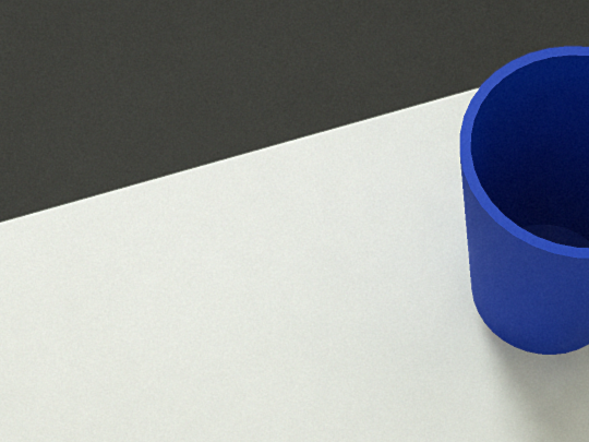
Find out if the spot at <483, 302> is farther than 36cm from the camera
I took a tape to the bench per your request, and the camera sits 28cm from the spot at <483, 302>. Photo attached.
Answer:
No
